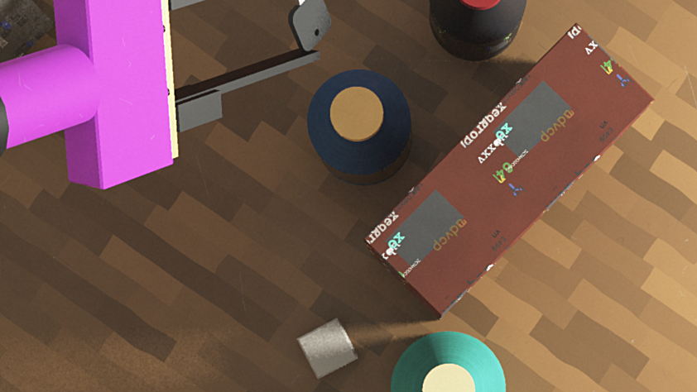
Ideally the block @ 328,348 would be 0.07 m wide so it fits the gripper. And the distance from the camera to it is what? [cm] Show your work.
Physical size ≈ 2.9 cm
Edges: (307, 359), (348, 337)
Size in pixels = √((348 − 307)² + (359 − 337)²) = 47 px
Focal length ≈ 2610 px
Depth = focal length × physical size ÷ size in pixels = 2610 × 2.9 ÷ 47 = 161.0 cm
